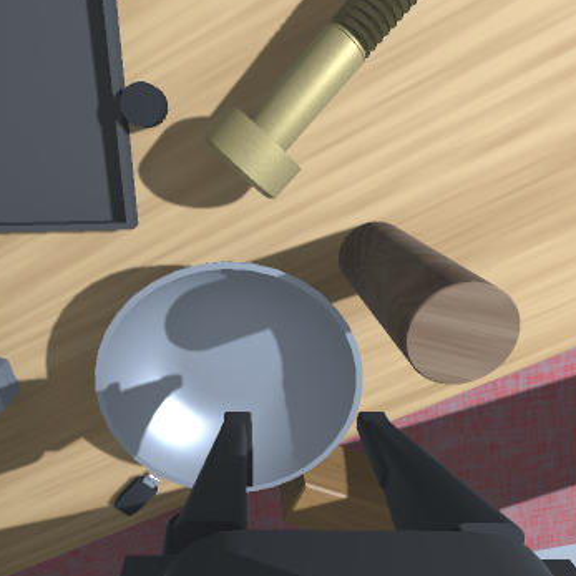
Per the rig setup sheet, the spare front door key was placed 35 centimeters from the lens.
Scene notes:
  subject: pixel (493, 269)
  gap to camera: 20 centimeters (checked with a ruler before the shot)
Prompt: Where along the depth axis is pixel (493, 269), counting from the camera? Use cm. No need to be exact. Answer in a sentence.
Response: That's 20 centimeters.

